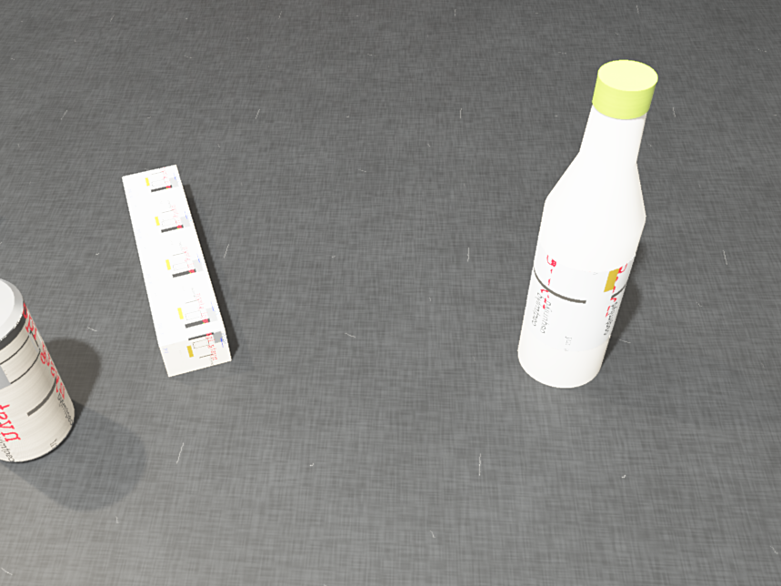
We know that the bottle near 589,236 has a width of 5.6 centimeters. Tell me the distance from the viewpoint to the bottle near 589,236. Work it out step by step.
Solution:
Real span = 5.6 cm (your figure)
Opposite edges: (544, 209), (639, 237)
Span in the image = sqrt((639 - 544)^2 + (237 - 209)^2) = 99 px
Focal length ≈ 830 px
Distance = focal length * real span / span in the image = 830 * 5.6 / 99 = 46.9 cm
